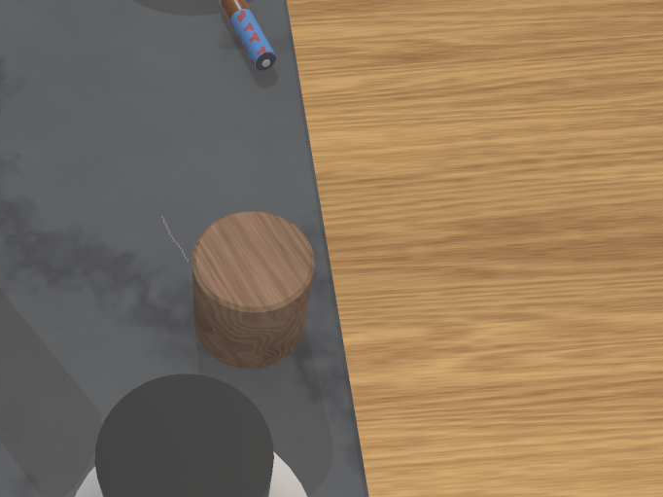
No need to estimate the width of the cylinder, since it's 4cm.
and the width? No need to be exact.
4cm
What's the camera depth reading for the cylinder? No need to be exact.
roughly 32cm
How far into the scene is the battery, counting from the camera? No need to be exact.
roughly 42cm
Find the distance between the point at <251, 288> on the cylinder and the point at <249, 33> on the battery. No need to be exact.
roughly 16cm
